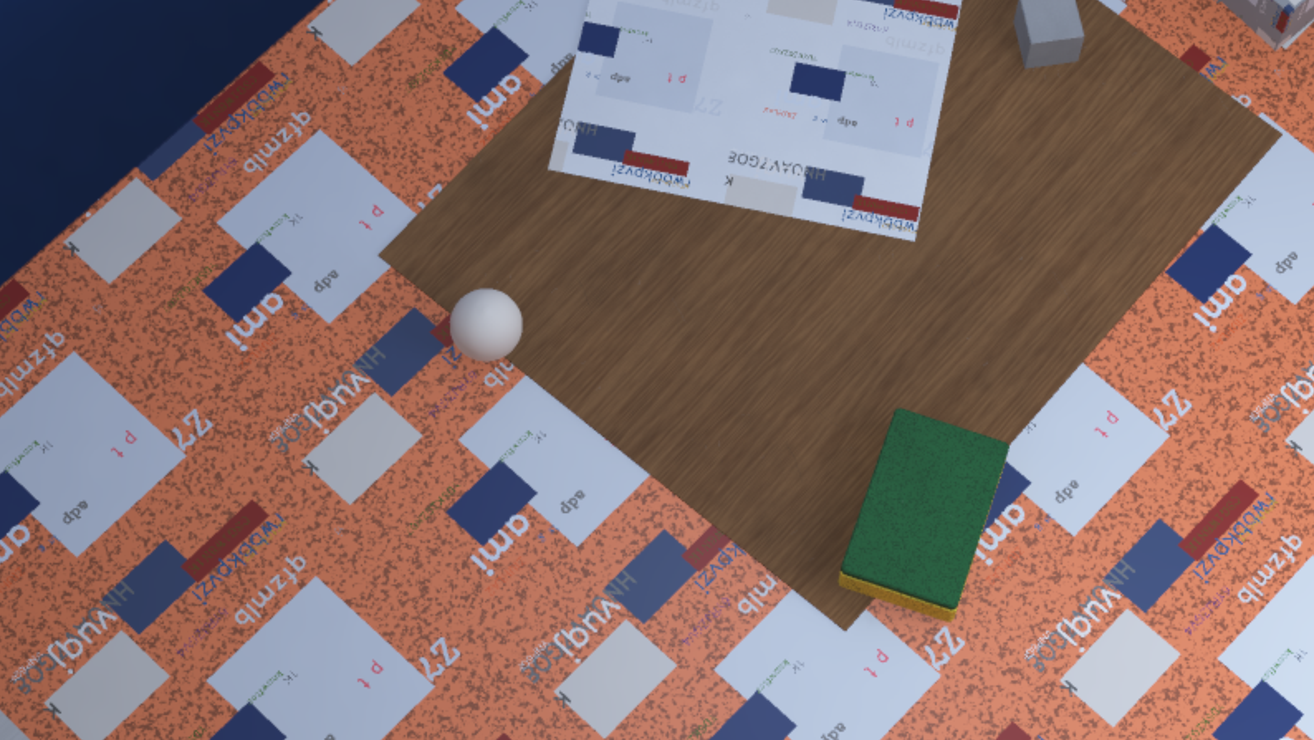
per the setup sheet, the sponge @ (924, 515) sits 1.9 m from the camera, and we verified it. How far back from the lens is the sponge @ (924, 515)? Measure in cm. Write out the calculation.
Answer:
Depth ≈ 190.0 cm, as given
No estimate is needed, so the answer is 190.0 cm.
